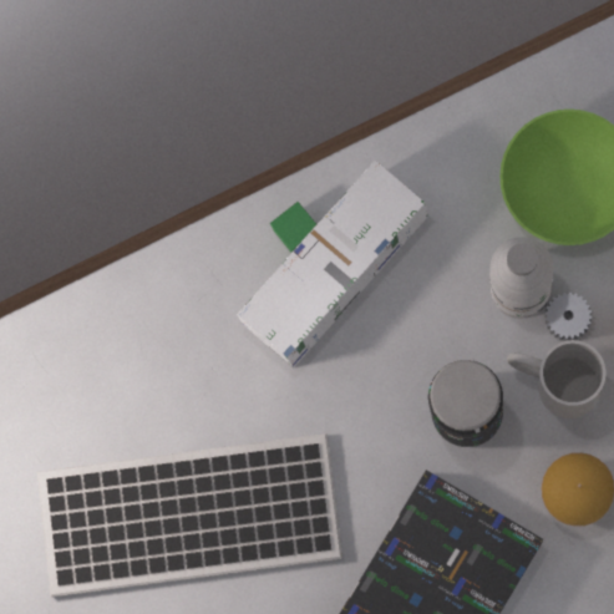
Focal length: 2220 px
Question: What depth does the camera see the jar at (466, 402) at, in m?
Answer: around 2.17 m

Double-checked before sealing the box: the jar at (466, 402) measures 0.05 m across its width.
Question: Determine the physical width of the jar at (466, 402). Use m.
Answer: 0.05 m

